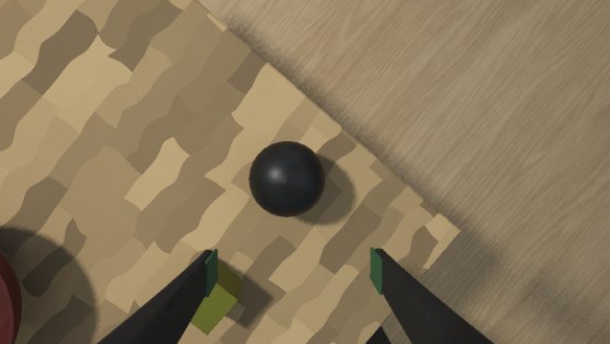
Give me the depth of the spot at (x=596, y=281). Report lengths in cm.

107 cm

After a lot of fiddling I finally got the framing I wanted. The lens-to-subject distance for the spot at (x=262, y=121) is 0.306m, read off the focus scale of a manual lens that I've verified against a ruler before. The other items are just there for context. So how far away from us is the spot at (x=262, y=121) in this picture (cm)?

30.6 cm

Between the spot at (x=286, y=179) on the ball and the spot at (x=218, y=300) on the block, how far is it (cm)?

12.5 cm

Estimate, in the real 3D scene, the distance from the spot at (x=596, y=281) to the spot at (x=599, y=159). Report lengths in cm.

41.1 cm

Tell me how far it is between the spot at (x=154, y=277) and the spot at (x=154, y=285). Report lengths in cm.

0.8 cm

